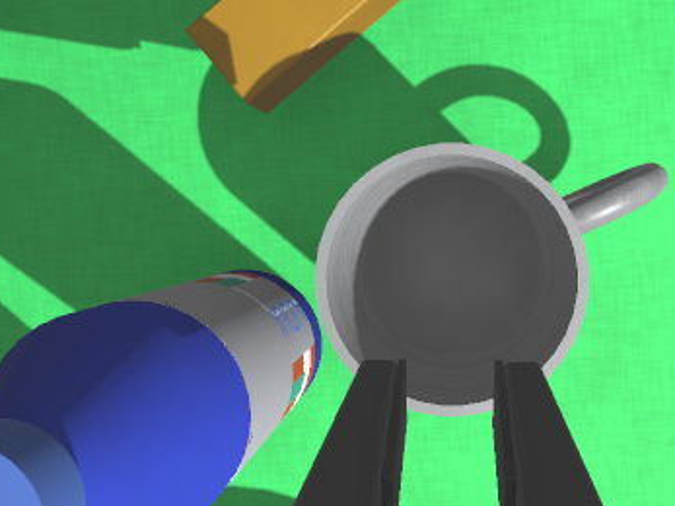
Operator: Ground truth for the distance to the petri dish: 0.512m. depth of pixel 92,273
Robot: ~0.312m.
